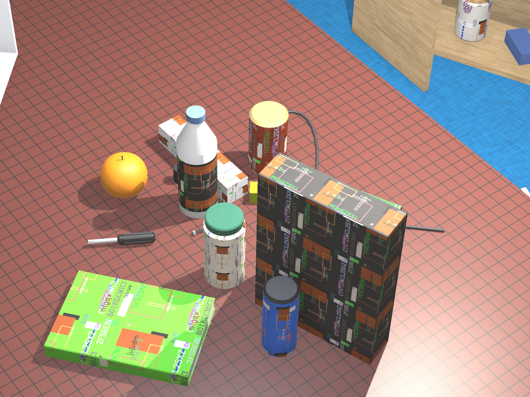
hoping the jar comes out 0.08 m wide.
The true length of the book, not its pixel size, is 0.23 m.
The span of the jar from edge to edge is 0.06 m.
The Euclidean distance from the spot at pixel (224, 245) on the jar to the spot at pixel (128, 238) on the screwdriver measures 0.21 m.
